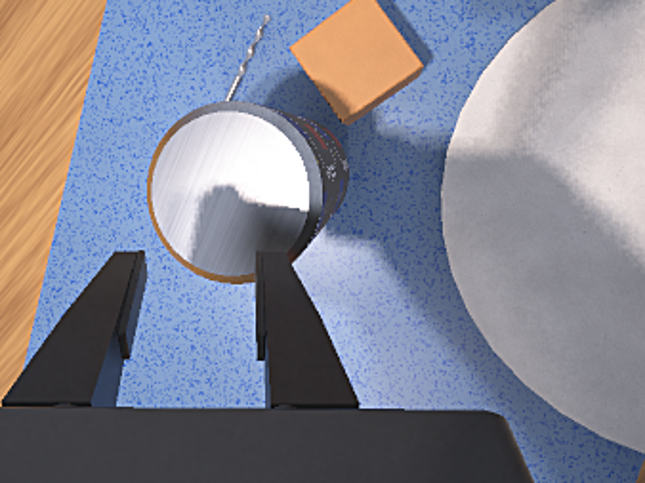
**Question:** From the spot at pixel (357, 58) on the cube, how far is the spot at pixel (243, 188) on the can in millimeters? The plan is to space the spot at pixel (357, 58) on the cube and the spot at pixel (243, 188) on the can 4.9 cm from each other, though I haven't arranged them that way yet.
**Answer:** 101 mm

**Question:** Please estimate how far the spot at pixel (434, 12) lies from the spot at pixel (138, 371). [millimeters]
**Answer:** 274 mm

